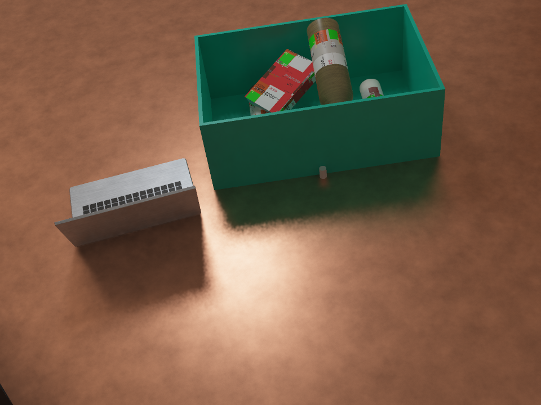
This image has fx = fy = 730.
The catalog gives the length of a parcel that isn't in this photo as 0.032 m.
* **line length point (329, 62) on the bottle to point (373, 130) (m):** 0.2
